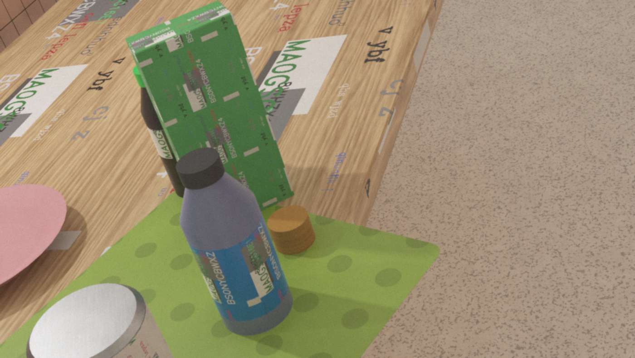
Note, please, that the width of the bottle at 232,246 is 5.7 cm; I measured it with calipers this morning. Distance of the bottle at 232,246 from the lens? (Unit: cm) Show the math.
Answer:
Actual span ≈ 5.7 cm (given)
Endpoints: (194, 256), (265, 225)
Span in the image = √((265 − 194)² + (256 − 225)²) = 77 px
Focal length ≈ 850 px
Distance from the camera = focal length × actual span ÷ span in the image = 850 × 5.7 ÷ 77 = 62.9 cm
